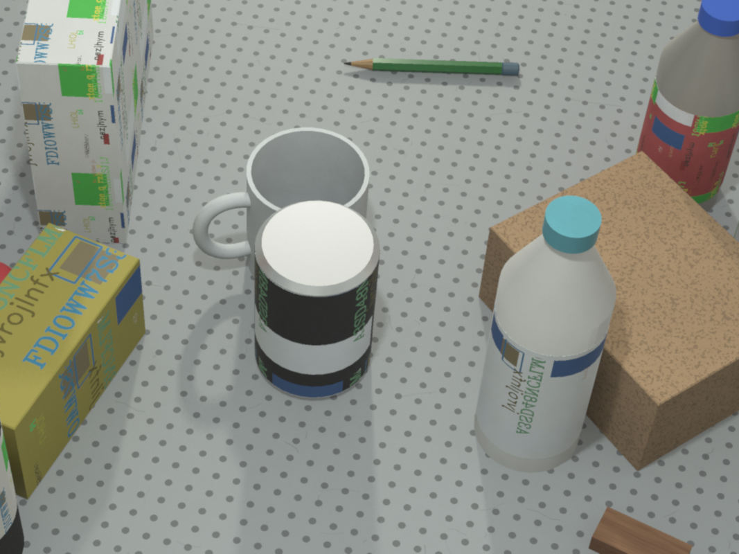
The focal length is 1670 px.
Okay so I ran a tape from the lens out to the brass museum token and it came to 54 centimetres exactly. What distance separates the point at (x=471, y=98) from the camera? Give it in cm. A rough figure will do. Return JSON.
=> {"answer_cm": 123}
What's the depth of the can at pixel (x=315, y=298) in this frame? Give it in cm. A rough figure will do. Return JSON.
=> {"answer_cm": 97}
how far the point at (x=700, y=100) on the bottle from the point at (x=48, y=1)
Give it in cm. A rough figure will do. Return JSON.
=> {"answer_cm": 42}
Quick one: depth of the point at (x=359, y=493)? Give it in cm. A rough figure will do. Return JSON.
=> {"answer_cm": 100}
